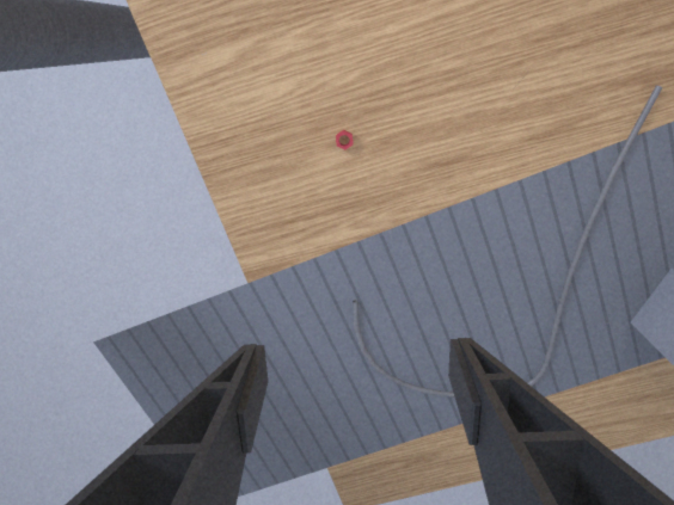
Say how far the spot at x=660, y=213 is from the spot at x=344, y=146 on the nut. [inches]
10.6 inches.
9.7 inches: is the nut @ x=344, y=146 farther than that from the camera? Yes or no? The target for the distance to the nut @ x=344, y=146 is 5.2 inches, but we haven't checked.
Yes.
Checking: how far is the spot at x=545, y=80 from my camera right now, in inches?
13.4 inches.
